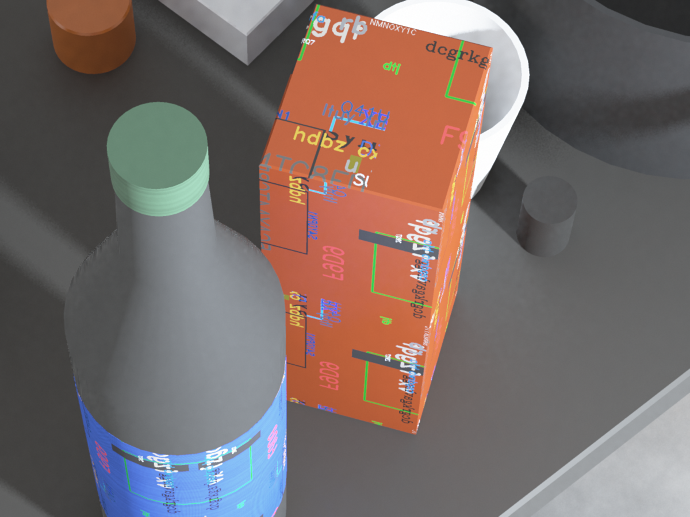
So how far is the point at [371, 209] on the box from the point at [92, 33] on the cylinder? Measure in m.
0.259

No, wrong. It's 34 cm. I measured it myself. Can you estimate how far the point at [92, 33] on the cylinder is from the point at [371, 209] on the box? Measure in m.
0.34

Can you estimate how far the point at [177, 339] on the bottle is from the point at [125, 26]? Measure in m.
0.41

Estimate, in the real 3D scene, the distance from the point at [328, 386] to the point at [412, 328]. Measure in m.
0.107

